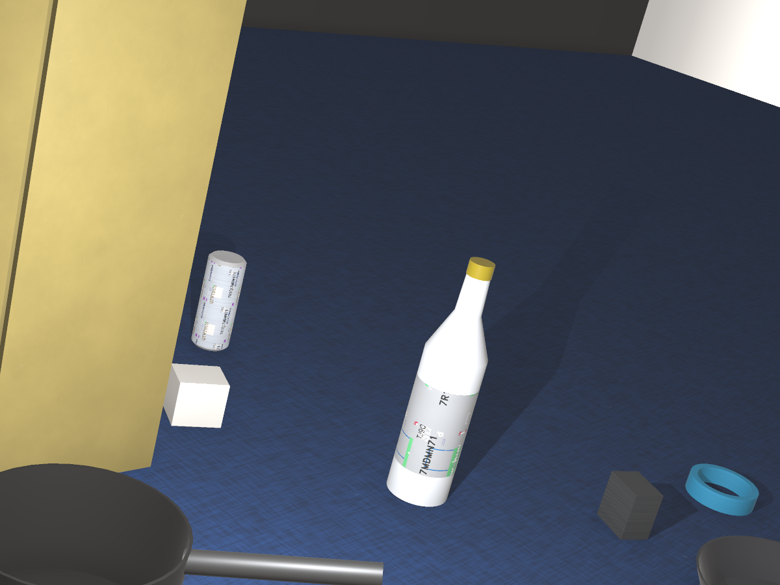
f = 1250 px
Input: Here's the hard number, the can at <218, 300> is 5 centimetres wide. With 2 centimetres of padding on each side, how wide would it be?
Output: 9 centimetres
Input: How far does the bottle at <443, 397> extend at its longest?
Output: Approximately 30 centimetres
